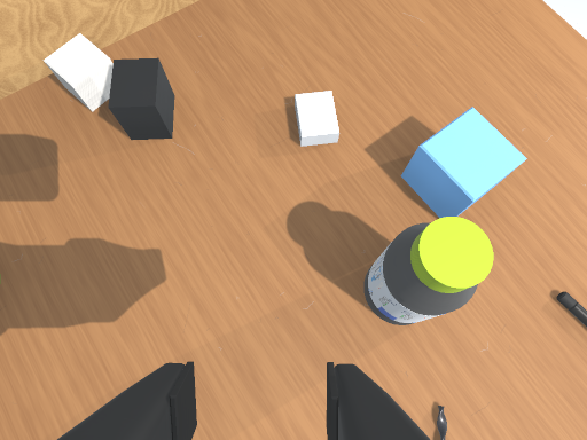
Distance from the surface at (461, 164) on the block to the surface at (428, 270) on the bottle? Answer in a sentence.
The direct distance between the surface at (428, 270) on the bottle and the surface at (461, 164) on the block works out to 97 mm.
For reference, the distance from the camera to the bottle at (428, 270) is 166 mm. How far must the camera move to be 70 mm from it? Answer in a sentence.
Going by the figure you gave, it's 96 mm.
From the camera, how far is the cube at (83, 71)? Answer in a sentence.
The range from the camera to the cube at (83, 71) is 270 mm.
